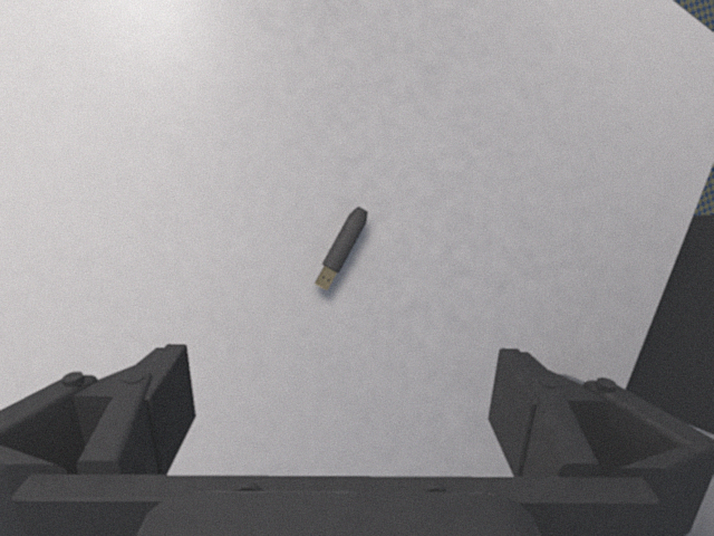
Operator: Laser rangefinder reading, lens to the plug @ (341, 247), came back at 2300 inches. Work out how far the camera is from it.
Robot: 2300 inches can't be right. It looks like about 9.5 inches.
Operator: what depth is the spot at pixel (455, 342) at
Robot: 10.9 inches
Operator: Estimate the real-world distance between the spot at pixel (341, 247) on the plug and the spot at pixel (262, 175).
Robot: 2.4 inches
